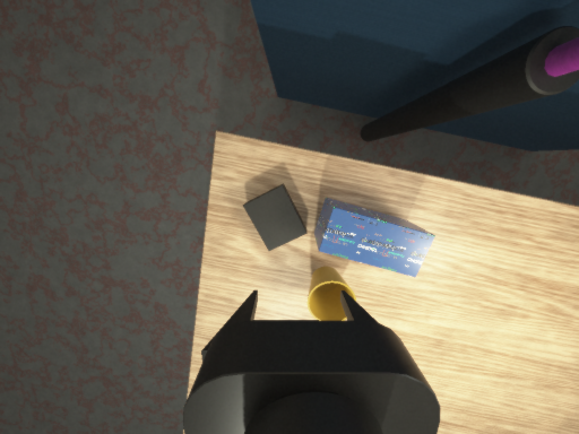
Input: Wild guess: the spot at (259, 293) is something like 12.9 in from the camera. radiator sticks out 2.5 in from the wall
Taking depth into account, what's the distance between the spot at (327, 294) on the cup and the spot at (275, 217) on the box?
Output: 7.6 in
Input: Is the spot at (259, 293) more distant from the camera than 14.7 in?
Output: yes
